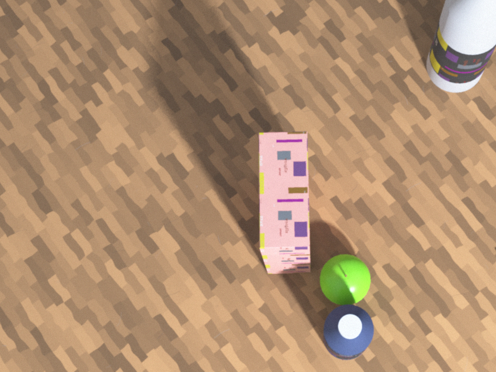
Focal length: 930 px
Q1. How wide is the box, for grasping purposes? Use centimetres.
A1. roughly 6.2 cm

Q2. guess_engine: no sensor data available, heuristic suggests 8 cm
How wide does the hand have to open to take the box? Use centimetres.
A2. roughly 6.2 cm

